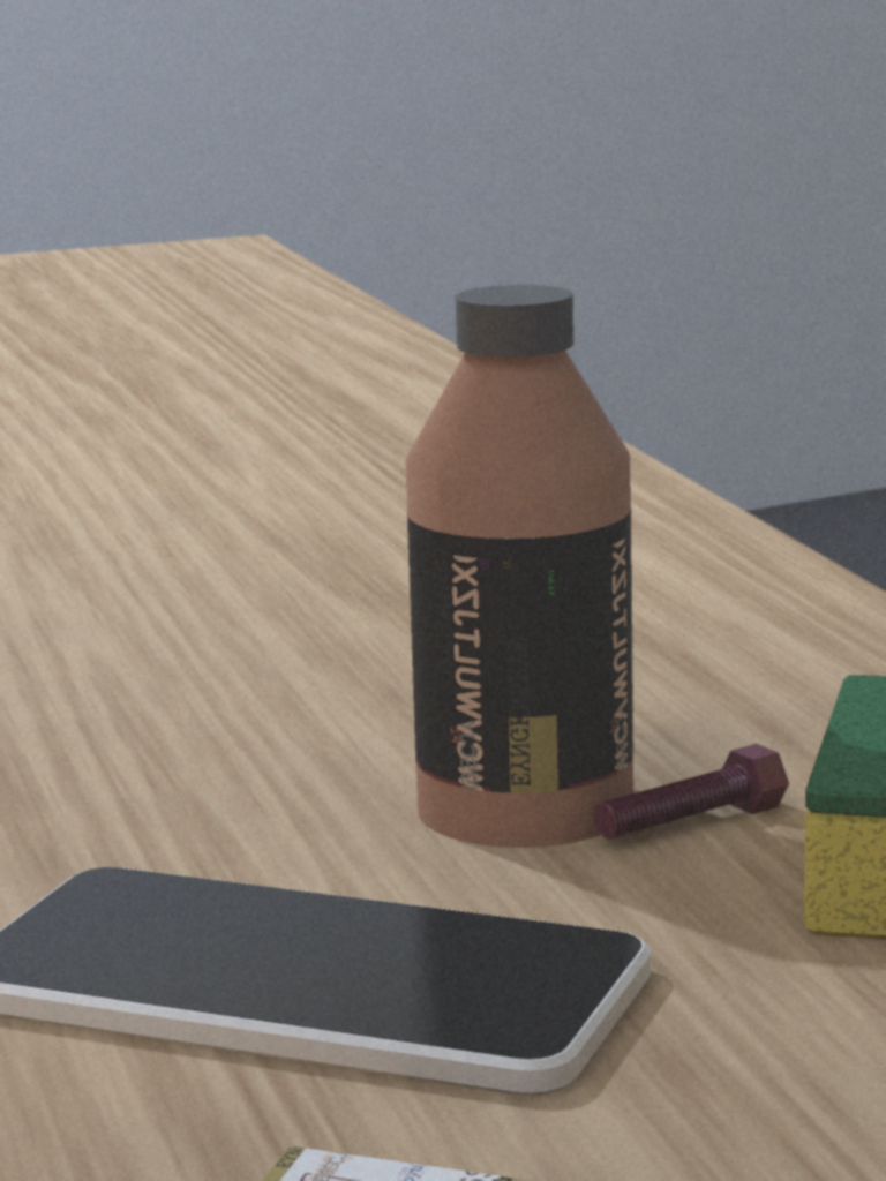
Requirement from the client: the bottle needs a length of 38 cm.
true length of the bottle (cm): 14.4
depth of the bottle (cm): 66
